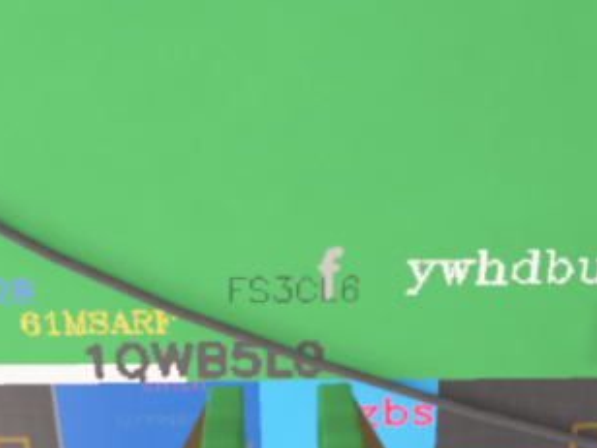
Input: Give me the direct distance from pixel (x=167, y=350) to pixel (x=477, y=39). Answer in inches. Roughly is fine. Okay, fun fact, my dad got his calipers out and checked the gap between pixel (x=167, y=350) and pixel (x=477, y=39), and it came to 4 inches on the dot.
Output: 4 inches.
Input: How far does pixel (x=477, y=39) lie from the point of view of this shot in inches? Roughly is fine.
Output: 6 inches.
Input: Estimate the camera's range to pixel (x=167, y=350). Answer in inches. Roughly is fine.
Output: 7 inches.
